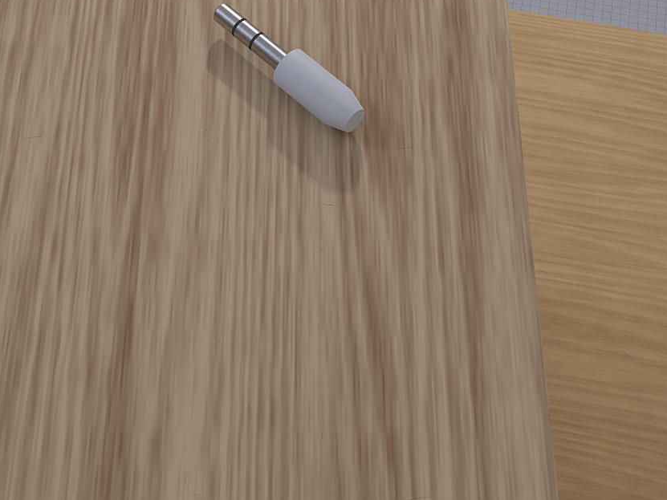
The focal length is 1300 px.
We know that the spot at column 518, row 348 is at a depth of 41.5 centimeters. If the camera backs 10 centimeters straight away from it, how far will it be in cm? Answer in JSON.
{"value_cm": 51.5}

